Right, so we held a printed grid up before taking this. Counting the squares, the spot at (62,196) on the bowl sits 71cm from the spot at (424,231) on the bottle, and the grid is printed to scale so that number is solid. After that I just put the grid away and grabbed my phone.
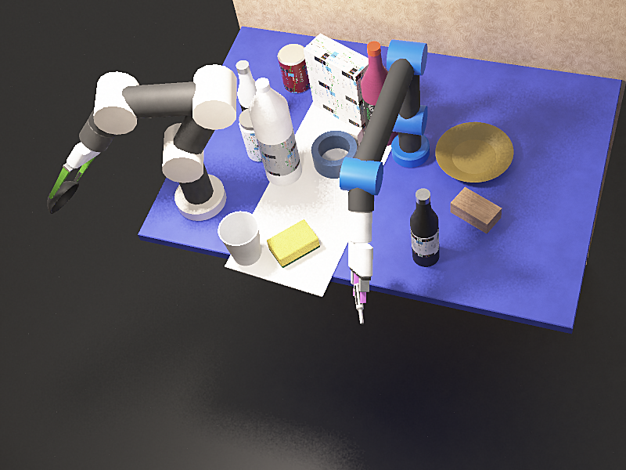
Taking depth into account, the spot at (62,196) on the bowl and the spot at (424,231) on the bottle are 71cm apart.
